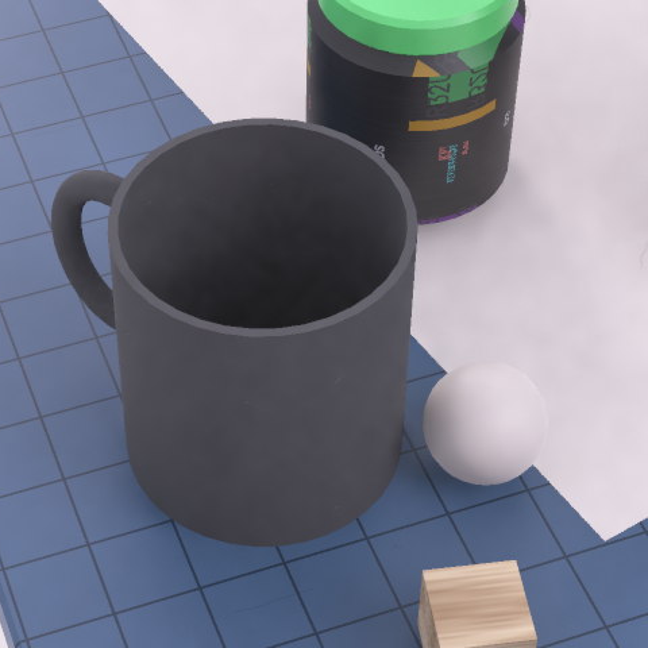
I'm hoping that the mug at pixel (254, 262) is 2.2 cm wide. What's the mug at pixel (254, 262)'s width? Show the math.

Distance ≈ 60.3 cm
Endpoints: (121, 380), (413, 279)
Span in the image = √((413 - 121)² + (380 - 279)²) = 309 px
Focal length ≈ 2000 px
True span = distance · span in the image / focal length = 60.3 · 309 / 2000 = 9.3 cm
